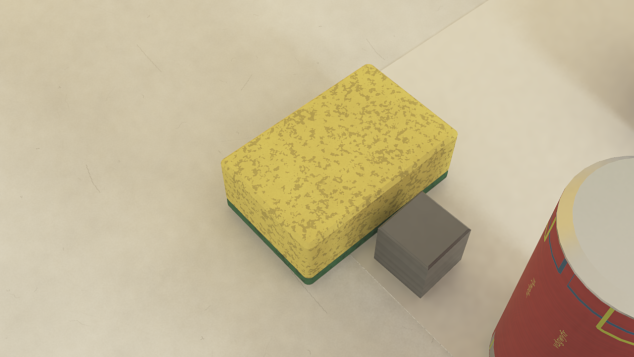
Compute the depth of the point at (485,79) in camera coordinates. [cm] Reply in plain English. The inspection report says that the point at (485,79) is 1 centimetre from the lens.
1 centimetre can't be right. It looks like about 44 centimetres.
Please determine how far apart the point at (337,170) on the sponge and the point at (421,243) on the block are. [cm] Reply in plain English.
approx 5.3 centimetres
